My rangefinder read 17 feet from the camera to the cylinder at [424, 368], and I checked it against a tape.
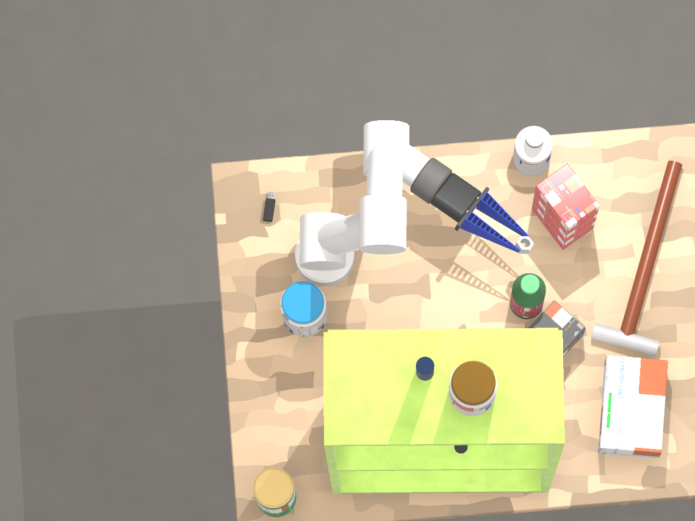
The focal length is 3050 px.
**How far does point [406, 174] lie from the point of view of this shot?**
The depth is 19 feet.

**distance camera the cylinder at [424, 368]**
It's 17 feet away.

